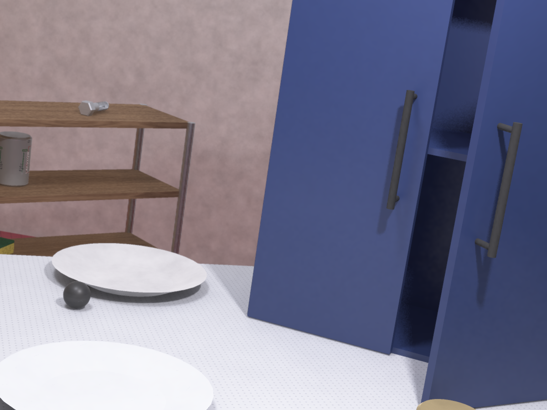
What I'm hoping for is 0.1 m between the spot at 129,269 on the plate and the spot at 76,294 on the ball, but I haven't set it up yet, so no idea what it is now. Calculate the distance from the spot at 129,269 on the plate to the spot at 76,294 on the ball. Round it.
Approximately 0.2 m.

